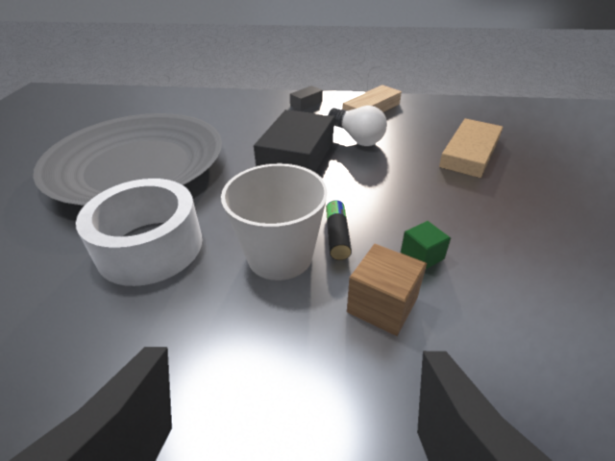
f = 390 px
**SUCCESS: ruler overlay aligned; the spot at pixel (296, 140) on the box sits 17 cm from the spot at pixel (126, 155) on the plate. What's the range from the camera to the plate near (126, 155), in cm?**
~38.3 cm

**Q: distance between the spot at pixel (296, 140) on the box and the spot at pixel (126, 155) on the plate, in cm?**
17 cm

